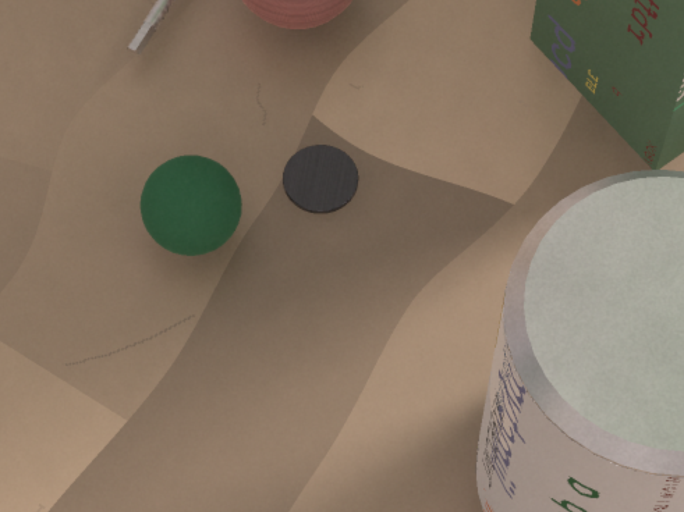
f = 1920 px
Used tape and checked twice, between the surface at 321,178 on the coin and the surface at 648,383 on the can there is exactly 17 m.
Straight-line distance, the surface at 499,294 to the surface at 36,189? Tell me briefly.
13.6 centimetres or so.
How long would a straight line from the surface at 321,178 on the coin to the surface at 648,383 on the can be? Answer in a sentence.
About 16.9 centimetres, going by the photo. Is 17 m a typo?
